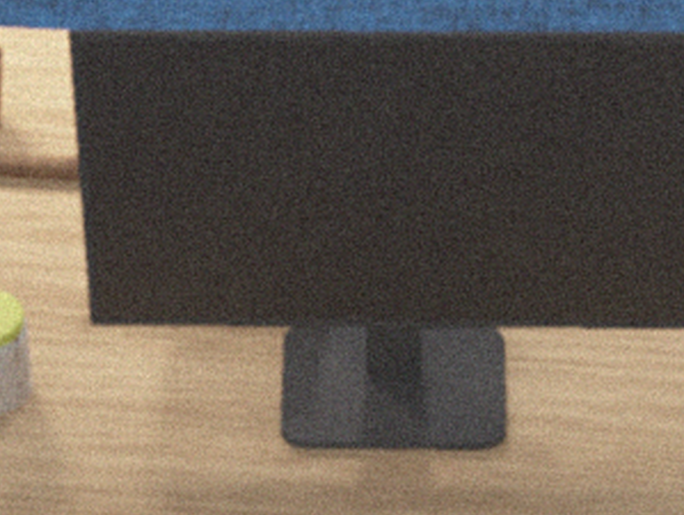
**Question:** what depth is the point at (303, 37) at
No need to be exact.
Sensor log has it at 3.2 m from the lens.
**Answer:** 3.2 m.

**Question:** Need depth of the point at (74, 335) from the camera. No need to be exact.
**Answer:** 3.6 m.

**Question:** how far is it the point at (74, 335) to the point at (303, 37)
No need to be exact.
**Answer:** 0.5 m.

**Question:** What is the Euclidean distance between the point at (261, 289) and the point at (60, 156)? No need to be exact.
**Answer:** 0.4 m.

